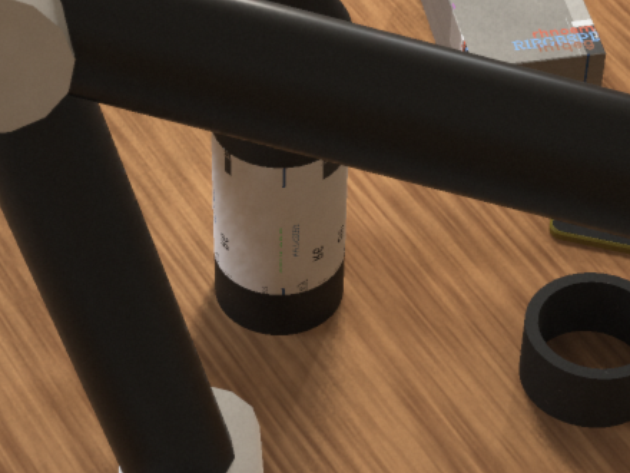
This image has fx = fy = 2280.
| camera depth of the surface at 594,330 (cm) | 153.6 |
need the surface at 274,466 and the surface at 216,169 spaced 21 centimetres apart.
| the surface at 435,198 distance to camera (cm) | 162.5 |
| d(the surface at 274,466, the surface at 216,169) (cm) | 19.3 |
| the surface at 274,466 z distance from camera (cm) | 145.2 |
